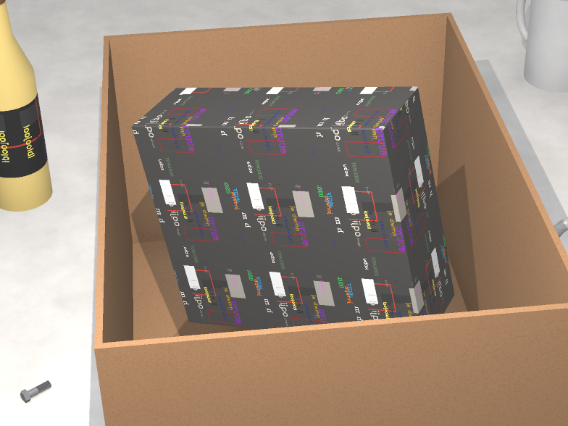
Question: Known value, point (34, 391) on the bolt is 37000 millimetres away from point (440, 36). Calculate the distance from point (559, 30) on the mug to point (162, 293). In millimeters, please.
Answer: Around 545 millimetres.

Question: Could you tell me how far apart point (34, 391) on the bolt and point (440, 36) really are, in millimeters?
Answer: Roughly 458 millimetres. The 37000 millimetres figure must have the wrong number or unit.

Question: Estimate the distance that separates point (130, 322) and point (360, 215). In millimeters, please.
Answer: It comes to 314 millimetres.

